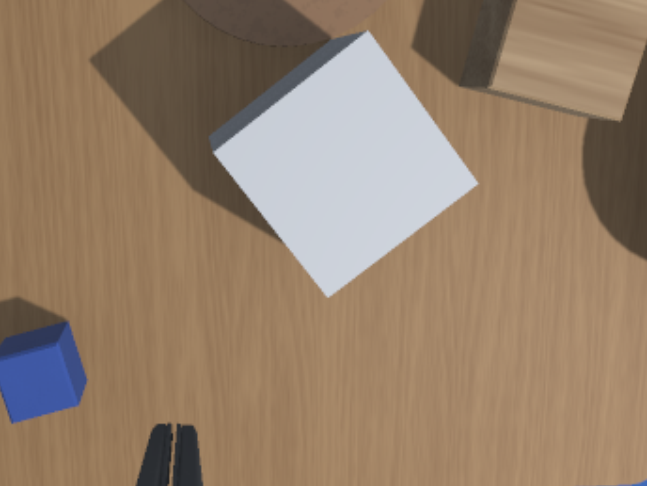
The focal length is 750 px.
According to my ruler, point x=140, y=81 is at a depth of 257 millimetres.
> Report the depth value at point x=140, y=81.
The scene depth at point x=140, y=81 is 257 millimetres.
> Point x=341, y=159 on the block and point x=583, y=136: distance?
The segment joining point x=341, y=159 on the block and point x=583, y=136 has a length of 115 millimetres.
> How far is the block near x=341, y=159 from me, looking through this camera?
In camera coordinates, the block near x=341, y=159 has a depth of 219 millimetres.
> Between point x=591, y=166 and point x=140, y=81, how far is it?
A straight line from point x=140, y=81 to point x=591, y=166 would be 168 millimetres long.
